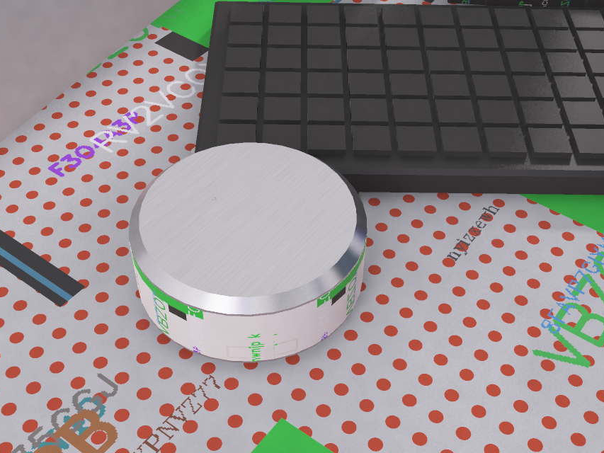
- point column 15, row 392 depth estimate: 0.292 metres
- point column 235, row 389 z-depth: 0.293 metres
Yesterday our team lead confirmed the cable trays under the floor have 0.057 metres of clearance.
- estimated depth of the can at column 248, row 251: 0.291 metres
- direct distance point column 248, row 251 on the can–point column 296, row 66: 0.135 metres
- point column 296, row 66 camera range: 0.396 metres
